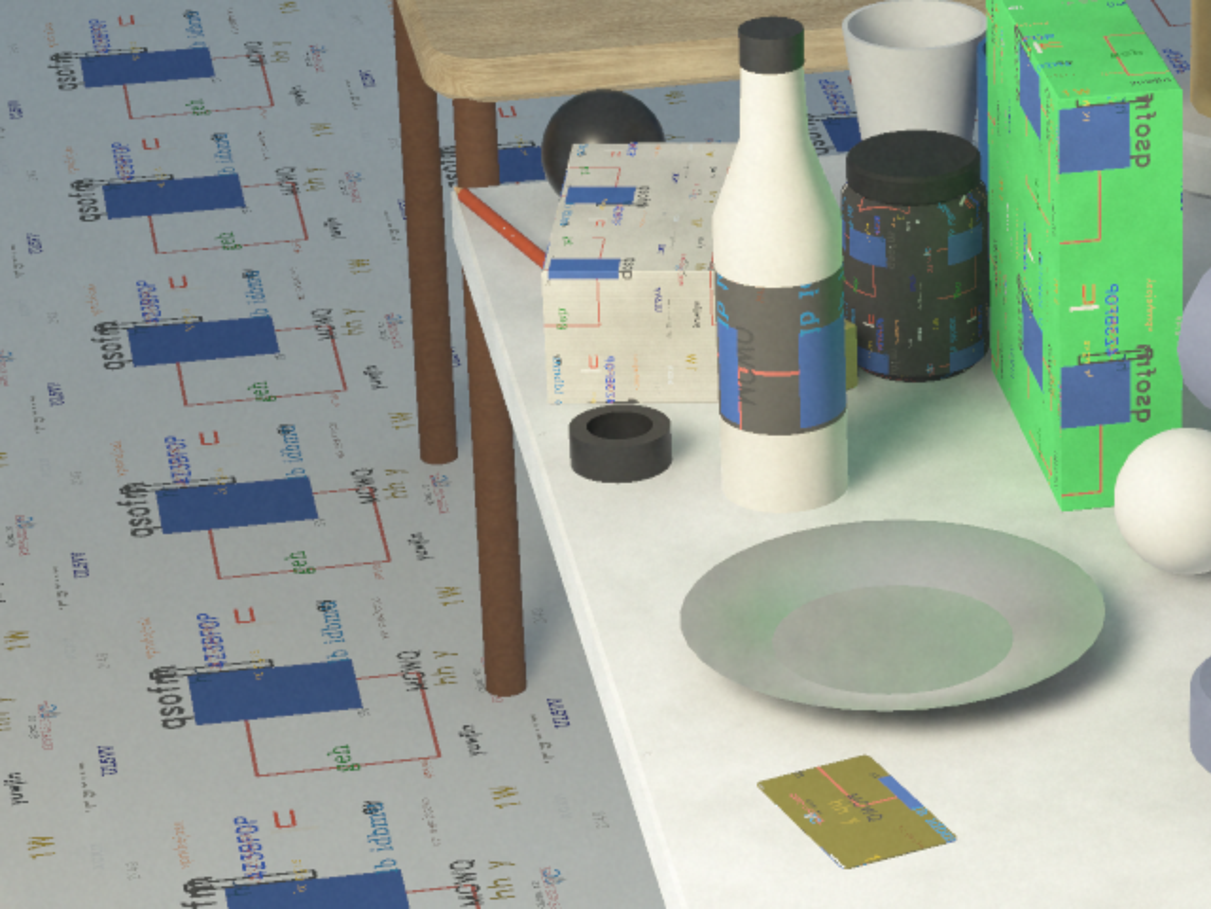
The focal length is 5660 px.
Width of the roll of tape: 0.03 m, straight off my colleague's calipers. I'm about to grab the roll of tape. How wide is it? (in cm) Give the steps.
Actual span = 3.0 cm (given)
So the width is 3.0 cm.
